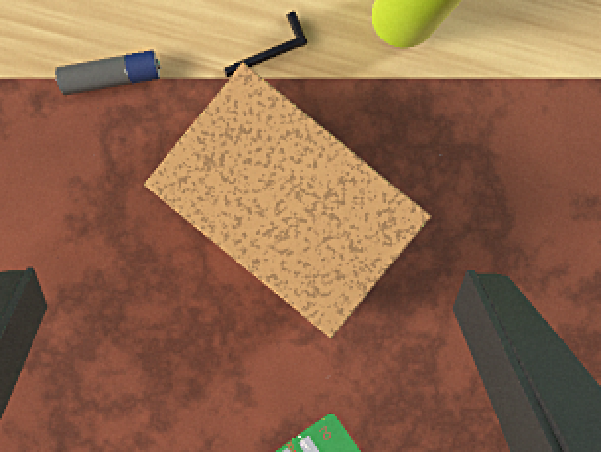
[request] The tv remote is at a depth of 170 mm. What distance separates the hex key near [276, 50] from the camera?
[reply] 264 mm
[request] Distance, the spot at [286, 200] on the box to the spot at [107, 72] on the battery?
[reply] 119 mm
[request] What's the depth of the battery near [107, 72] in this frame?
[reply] 246 mm
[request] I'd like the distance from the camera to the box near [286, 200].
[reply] 207 mm
